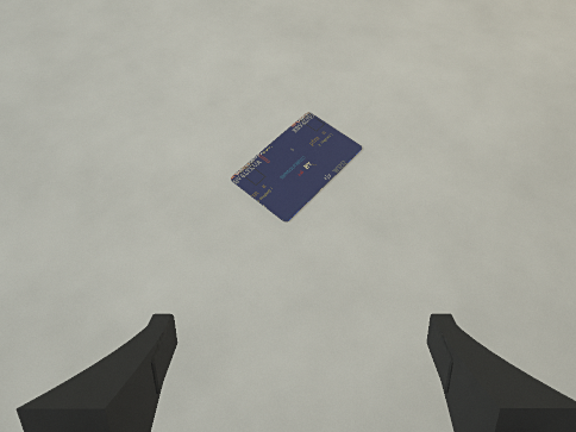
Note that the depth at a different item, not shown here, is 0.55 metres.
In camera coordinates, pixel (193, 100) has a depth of 0.36 metres.
